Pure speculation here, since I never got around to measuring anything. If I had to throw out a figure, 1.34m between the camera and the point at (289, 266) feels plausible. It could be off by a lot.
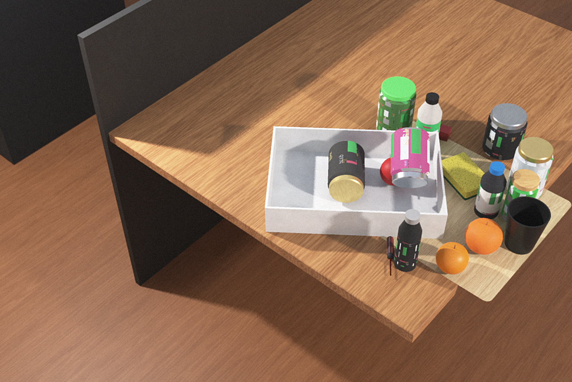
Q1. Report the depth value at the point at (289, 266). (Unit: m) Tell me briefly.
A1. I'd say 2.39m.

